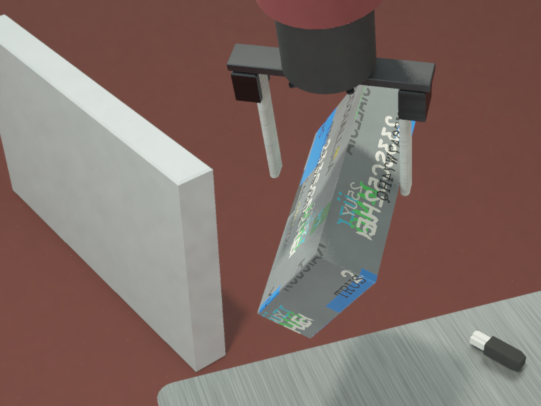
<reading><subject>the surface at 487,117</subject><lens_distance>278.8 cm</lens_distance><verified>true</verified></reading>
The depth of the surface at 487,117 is 278.8 cm.
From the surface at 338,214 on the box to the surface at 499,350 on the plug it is 34.8 cm.
